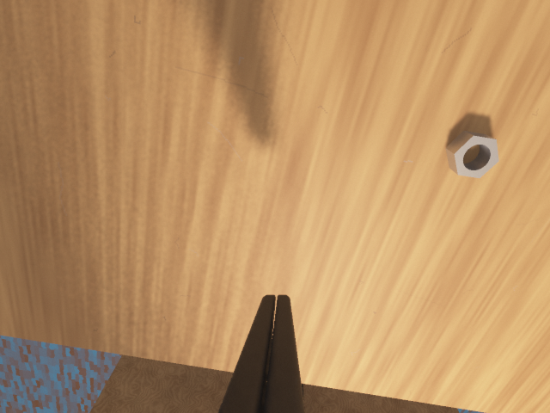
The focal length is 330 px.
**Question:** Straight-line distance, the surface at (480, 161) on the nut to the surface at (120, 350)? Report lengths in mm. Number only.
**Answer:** 249

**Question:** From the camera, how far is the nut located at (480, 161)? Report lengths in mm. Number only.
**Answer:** 152

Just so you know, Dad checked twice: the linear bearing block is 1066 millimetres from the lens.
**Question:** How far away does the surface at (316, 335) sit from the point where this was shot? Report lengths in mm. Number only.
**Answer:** 215

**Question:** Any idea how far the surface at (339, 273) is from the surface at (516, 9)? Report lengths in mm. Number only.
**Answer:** 150

